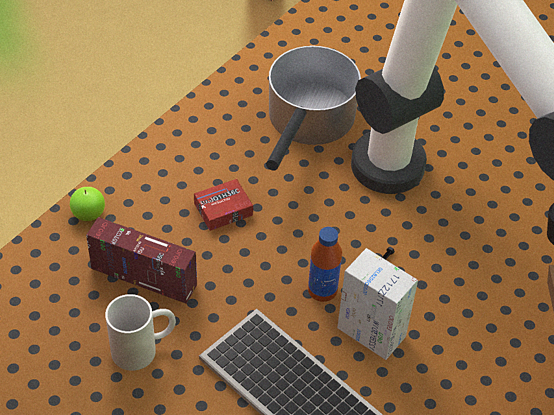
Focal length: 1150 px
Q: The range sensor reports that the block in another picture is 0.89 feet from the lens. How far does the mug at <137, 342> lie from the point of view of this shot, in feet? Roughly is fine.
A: 6 feet
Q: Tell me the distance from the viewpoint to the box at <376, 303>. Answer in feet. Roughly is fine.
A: 6 feet
